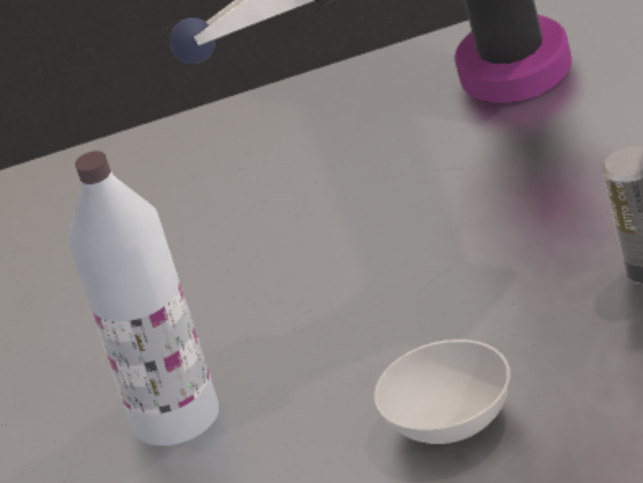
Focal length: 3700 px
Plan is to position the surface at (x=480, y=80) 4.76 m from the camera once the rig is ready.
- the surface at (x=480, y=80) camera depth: 3.87 m
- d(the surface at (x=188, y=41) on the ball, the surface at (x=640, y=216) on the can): 0.47 m
